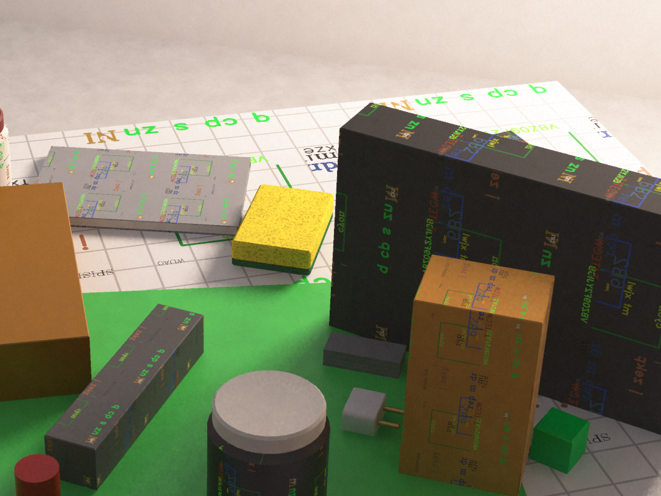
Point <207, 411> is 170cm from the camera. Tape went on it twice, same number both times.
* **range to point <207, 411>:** 170cm
